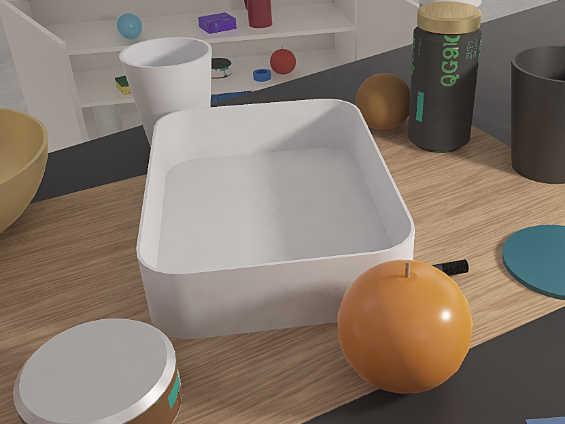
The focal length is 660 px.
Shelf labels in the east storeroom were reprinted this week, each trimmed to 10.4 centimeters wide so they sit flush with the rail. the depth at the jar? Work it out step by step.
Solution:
Actual size ~ 5.8 cm
Opposite edges: (411, 74), (476, 79)
Apparent size = sqrt((476 - 411)**2 + (79 - 74)**2) = 65 px
Depth = focal length * actual size / apparent size = 660 * 5.8 / 65 = 58.9 cm
